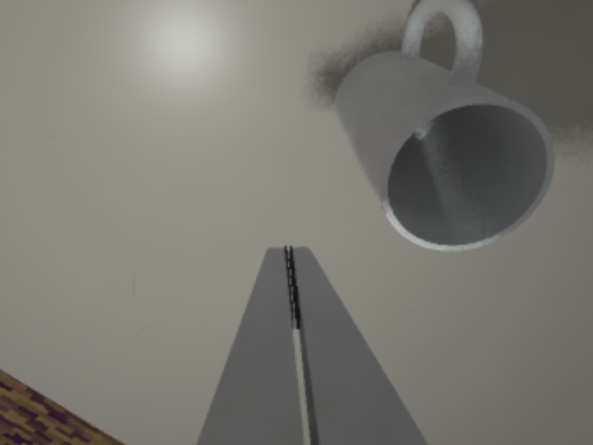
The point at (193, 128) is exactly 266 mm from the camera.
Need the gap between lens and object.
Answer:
266 mm
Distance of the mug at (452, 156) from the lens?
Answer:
248 mm
